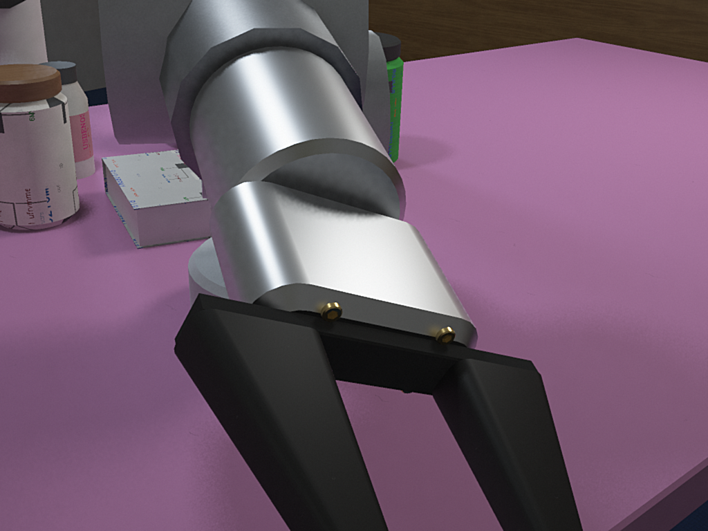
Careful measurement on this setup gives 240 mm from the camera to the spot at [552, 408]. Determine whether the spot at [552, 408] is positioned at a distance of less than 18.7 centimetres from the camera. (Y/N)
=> N
